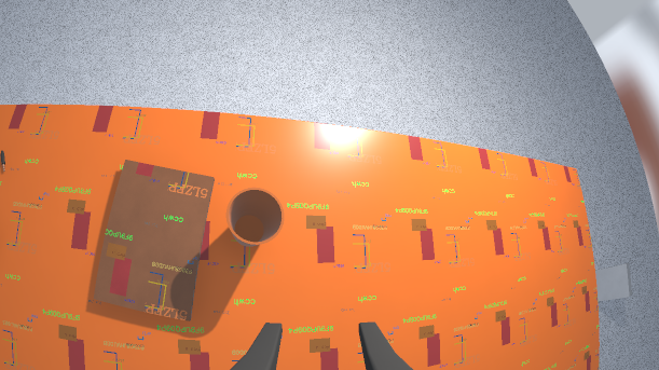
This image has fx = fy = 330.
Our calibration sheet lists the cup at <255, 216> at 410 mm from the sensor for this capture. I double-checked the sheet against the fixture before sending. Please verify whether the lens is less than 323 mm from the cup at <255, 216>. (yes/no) No.
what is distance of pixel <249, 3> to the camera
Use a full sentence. The camera sees pixel <249, 3> at a depth of 1275 mm.
